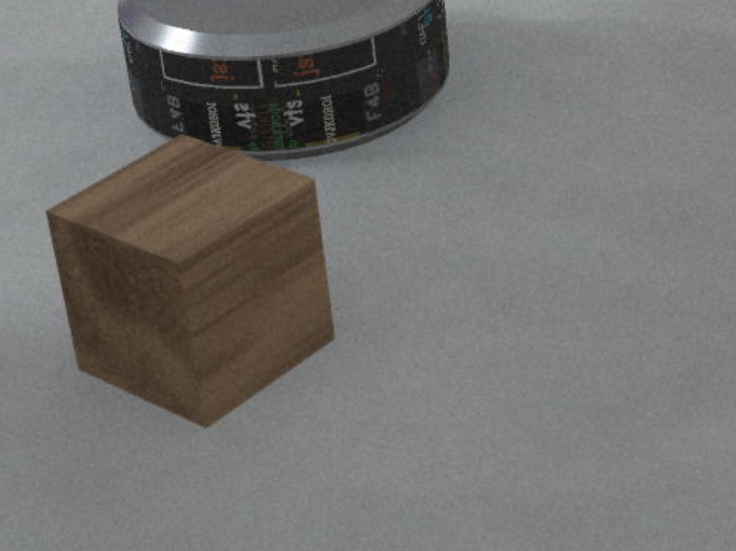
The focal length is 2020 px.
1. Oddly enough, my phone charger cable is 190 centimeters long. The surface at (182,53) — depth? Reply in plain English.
Estimated at 49.6 centimeters.
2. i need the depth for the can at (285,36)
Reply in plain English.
That's 49 centimeters.
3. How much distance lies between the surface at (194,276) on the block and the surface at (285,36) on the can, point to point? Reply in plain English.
11.2 centimeters or so.
